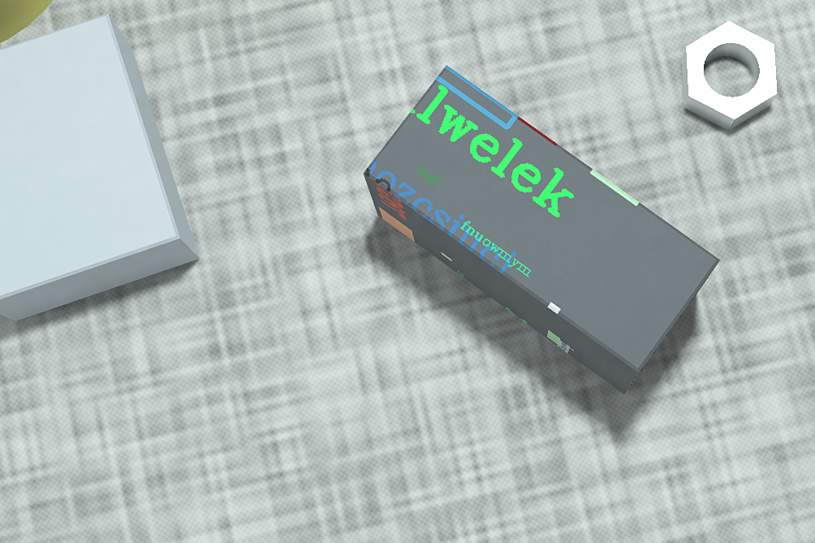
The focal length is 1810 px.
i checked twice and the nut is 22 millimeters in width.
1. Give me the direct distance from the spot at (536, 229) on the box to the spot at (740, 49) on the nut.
Measured point to point, the spot at (536, 229) on the box and the spot at (740, 49) on the nut are 76 millimeters apart.
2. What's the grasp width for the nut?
Edge to edge, the nut spans 22 millimeters.
